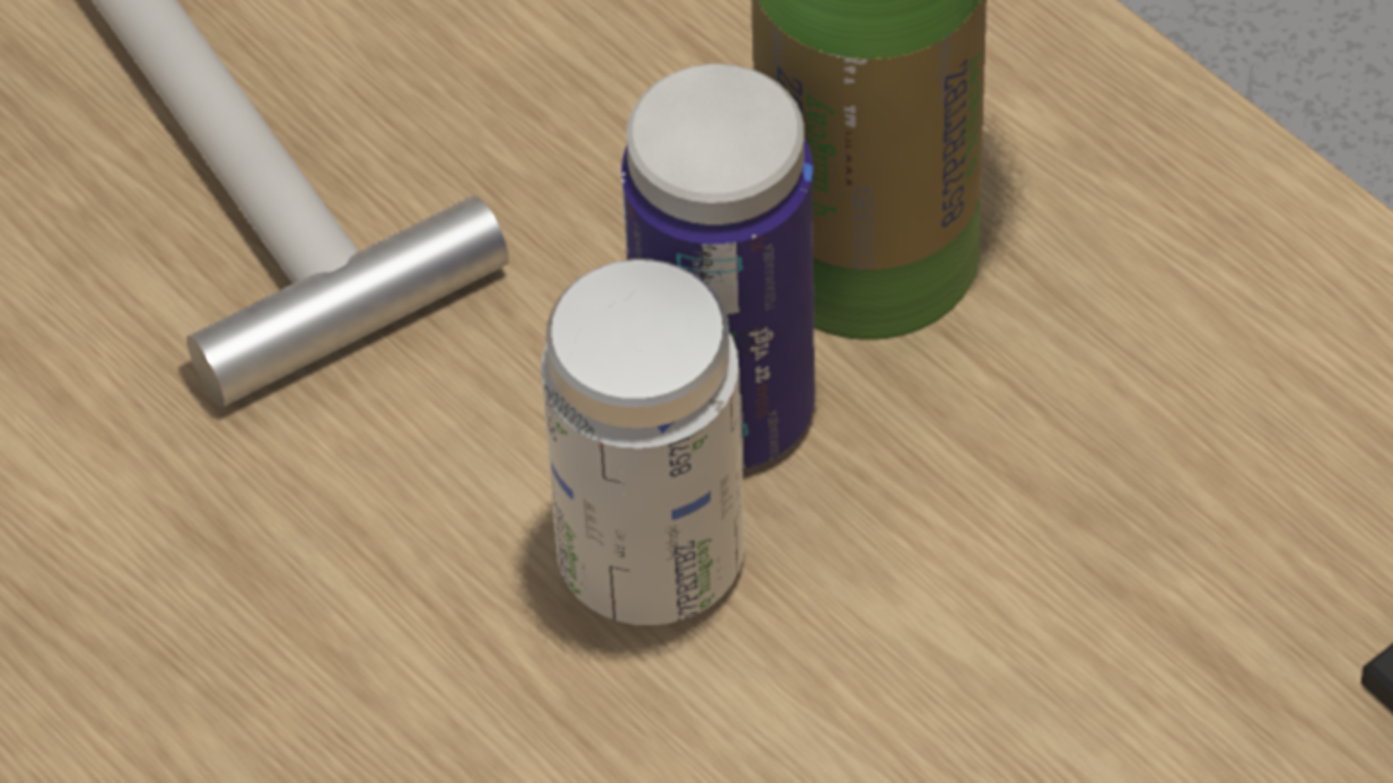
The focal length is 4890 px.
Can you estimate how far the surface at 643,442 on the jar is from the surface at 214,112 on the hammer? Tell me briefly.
About 0.9 feet apart.
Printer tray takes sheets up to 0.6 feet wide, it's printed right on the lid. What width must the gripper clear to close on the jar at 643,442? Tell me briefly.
I'd estimate 0.2 feet.
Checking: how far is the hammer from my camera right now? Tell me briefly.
Roughly 5.6 feet from the viewpoint.
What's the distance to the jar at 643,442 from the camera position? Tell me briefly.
Its depth is about 4.9 feet.
